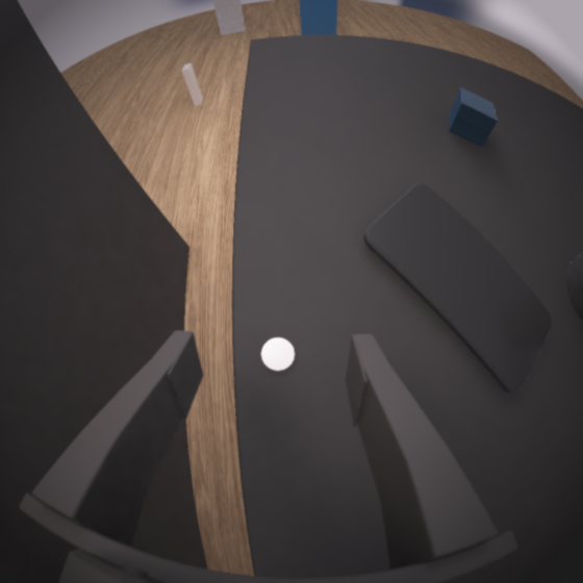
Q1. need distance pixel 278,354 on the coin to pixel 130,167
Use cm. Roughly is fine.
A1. 146 centimeters

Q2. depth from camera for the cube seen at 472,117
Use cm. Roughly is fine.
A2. 17 centimeters

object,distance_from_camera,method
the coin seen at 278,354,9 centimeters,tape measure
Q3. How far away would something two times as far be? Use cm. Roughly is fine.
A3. 18 centimeters

